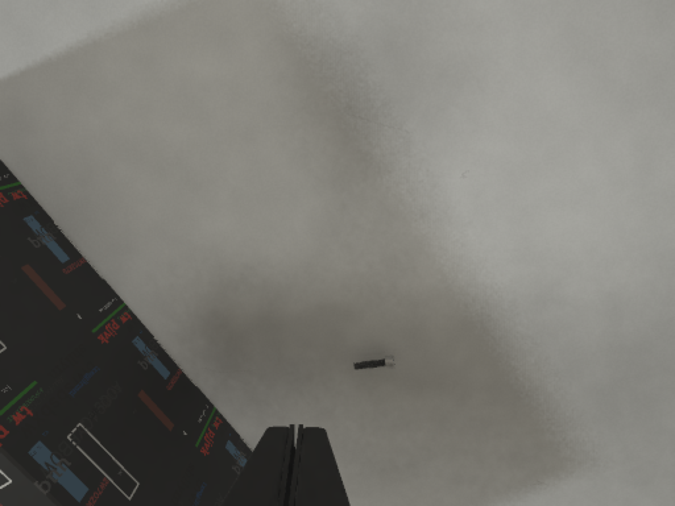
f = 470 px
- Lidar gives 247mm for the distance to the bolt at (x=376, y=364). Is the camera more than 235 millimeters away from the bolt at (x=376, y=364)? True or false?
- true
